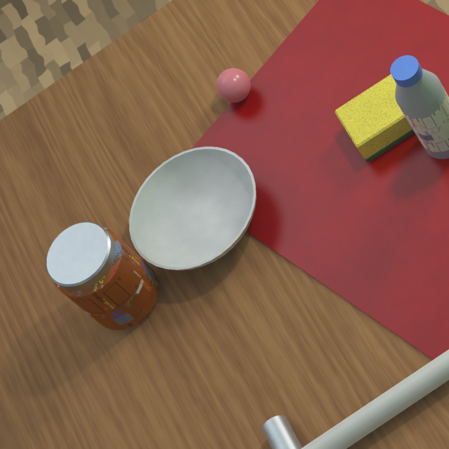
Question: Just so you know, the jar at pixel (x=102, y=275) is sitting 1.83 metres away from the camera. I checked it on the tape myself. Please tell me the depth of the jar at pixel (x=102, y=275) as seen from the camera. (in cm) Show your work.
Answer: Depth ≈ 183.0 cm, as given
There's nothing to calculate: the depth is 183.0 cm.
